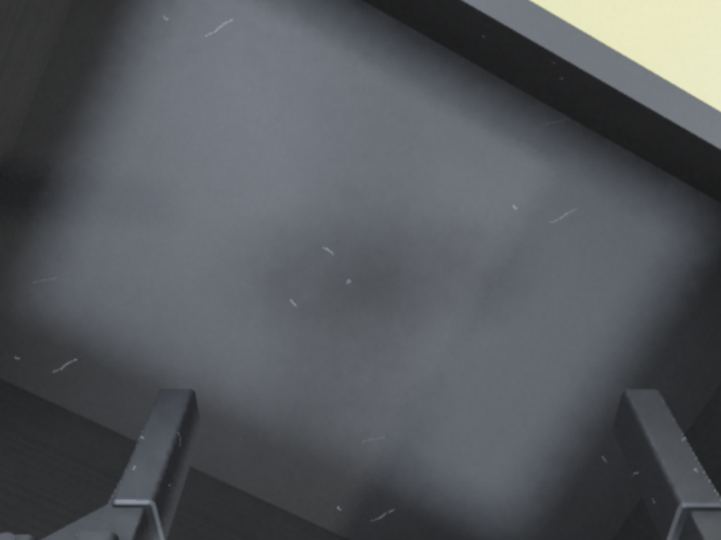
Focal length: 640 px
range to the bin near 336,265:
21.9 centimetres.
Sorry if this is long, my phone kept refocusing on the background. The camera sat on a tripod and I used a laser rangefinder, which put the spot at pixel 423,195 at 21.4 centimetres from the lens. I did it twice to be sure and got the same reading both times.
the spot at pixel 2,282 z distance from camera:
22 centimetres.
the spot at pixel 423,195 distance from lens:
21.4 centimetres.
